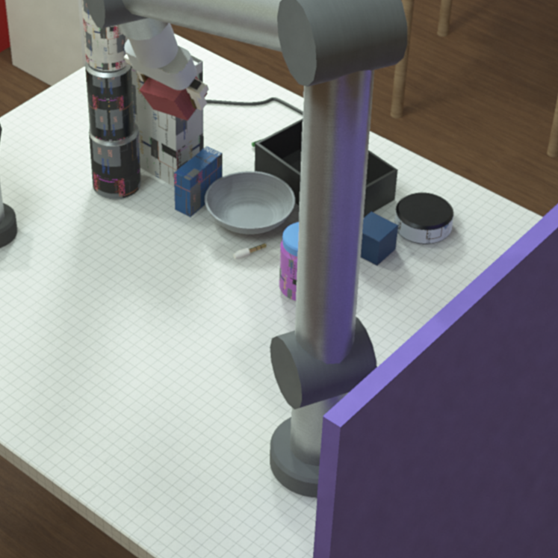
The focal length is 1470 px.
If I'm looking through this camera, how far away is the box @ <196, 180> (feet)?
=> 7.1
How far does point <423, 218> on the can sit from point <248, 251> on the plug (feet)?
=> 0.9
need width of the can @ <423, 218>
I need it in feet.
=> 0.3
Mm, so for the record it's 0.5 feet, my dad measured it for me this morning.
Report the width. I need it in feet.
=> 0.5
